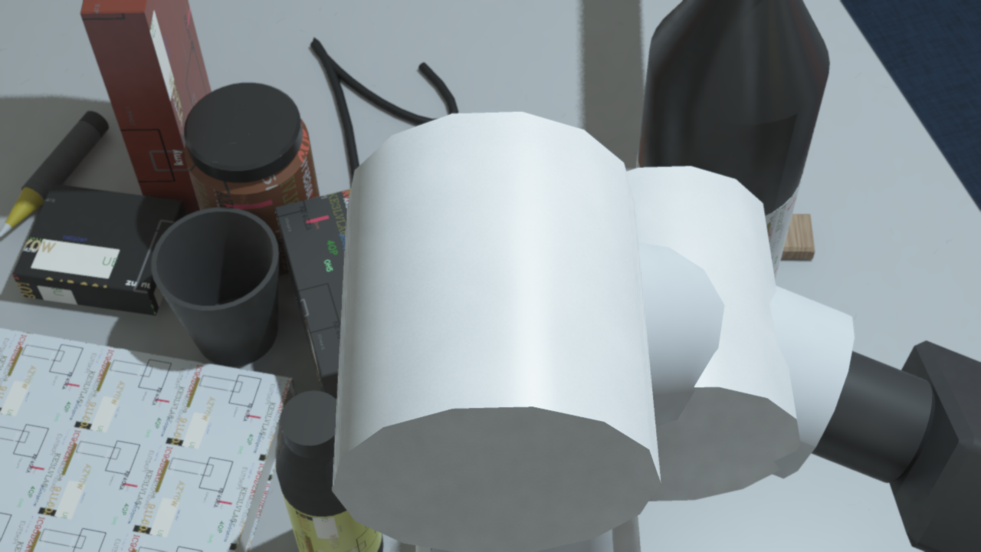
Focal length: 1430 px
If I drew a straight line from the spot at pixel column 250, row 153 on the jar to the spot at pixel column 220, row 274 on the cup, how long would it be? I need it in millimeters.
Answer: 93 mm
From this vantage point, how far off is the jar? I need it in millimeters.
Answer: 827 mm
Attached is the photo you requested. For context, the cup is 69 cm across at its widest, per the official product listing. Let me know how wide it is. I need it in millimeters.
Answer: Roughly 69 mm. The 69 cm figure must have the wrong number or unit.
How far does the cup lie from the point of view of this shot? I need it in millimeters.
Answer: 882 mm
